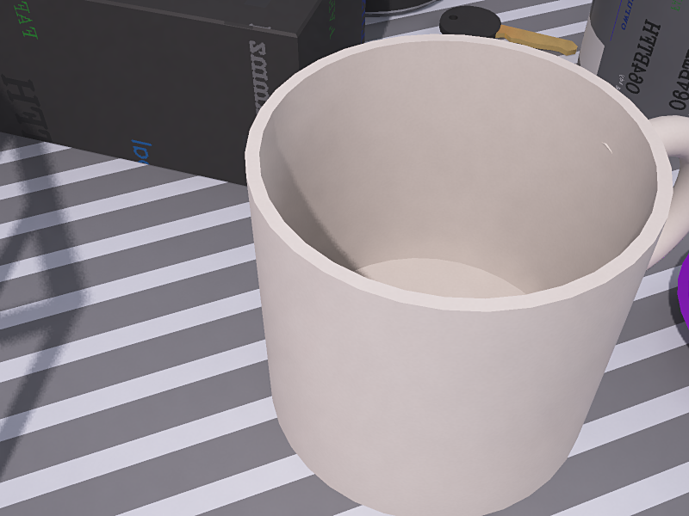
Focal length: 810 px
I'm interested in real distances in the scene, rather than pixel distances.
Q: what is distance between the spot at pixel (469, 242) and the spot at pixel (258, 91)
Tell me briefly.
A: Close to 8.1 centimetres.
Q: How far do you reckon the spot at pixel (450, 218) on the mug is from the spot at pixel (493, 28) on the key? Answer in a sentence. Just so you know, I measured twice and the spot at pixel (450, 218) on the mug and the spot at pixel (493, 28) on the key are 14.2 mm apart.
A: That 14.2 mm doesn't fit this picture. I'd estimate 14.2 centimetres.
